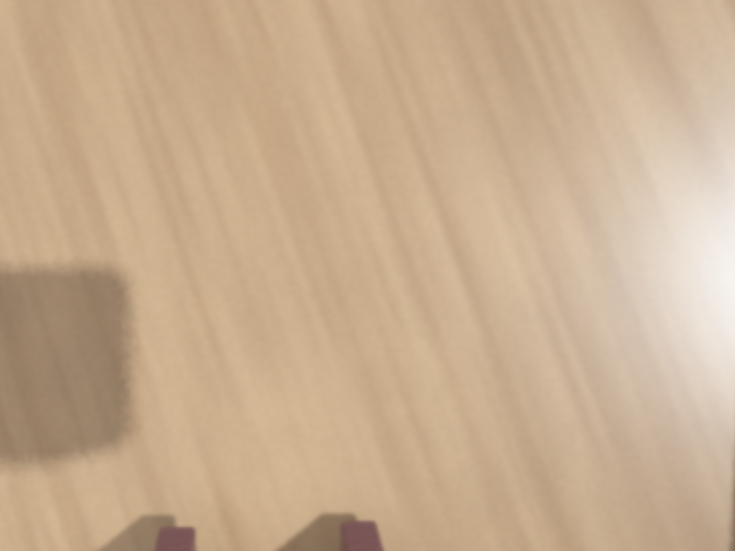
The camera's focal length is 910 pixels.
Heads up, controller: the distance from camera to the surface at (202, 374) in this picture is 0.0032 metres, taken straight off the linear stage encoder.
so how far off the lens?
I think there's been a mix-up: it looks like 0.123 metres, not 0.0032 metres.
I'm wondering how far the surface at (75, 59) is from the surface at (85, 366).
~0.044 metres
